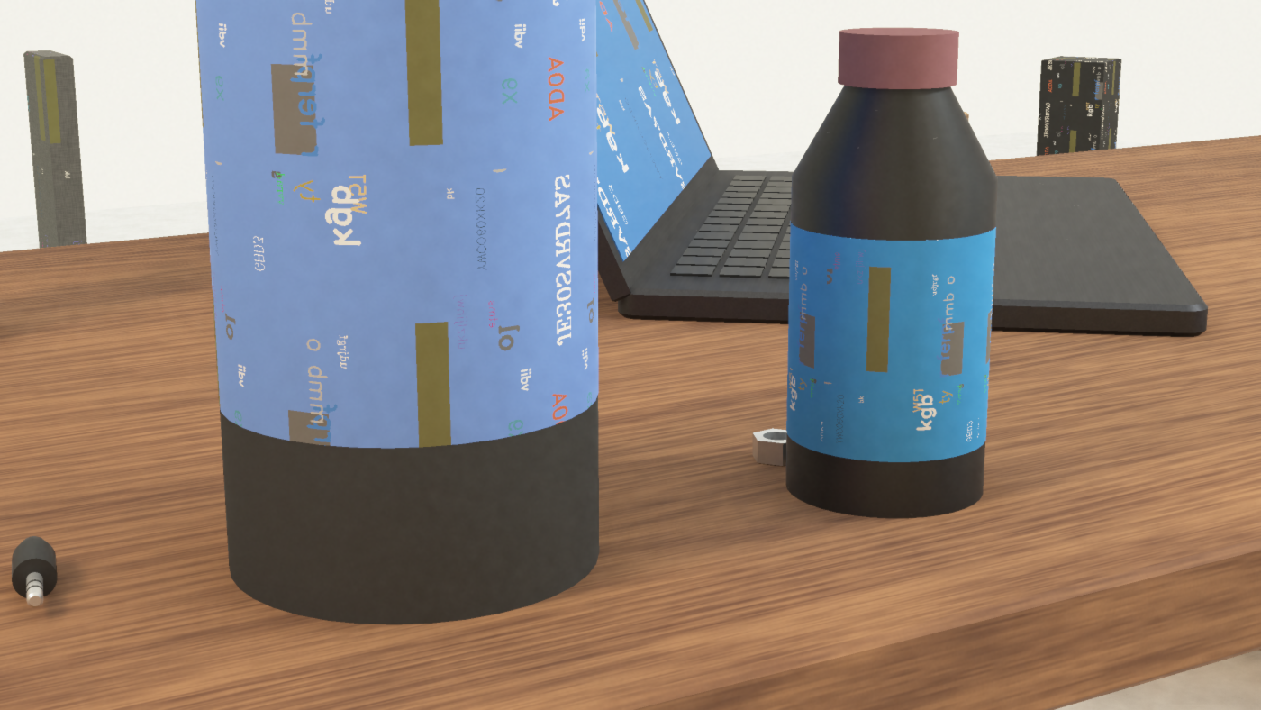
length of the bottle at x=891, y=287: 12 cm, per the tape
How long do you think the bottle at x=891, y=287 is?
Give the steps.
Physical size: about 12.0 cm, as given
So the length is 12.0 cm.
